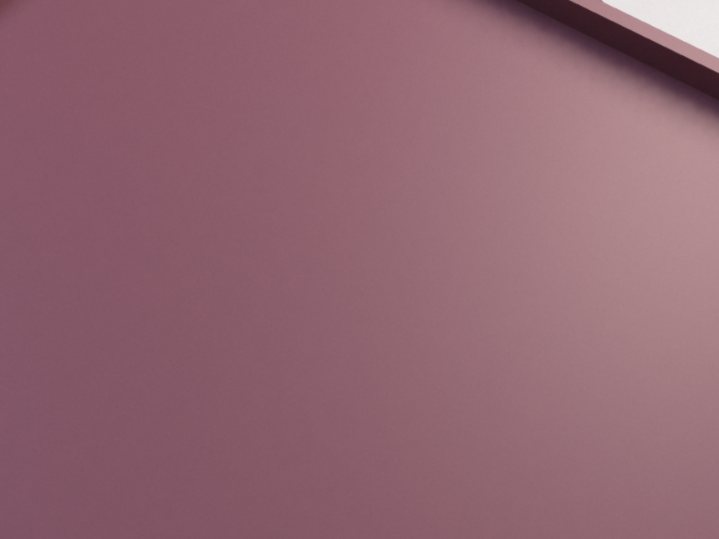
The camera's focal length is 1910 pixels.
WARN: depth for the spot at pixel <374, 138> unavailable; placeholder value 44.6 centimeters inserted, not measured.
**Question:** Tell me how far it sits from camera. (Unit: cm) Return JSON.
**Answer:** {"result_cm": 38.8}

